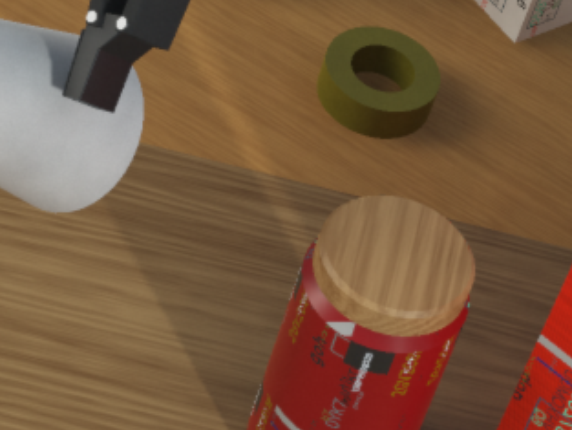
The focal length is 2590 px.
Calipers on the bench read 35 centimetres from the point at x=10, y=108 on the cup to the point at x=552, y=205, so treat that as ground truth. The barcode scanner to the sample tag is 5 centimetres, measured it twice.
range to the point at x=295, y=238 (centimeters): 117.8
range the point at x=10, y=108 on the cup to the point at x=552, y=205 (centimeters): 35
